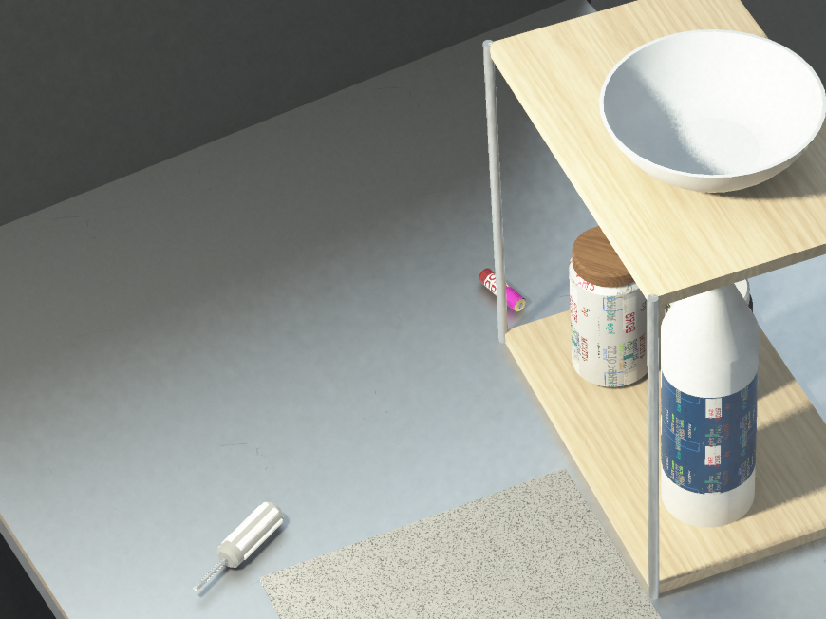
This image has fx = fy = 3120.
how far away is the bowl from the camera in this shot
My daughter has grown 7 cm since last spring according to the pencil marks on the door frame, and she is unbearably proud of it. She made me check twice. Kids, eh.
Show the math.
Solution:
Physical span: about 16.7 cm
Edges: (600, 111), (825, 111)
Span in pixels = 825 - 600 = 225 px
Distance = focal length * physical span / span in pixels = 3120 * 16.7 / 225 = 231.6 cm
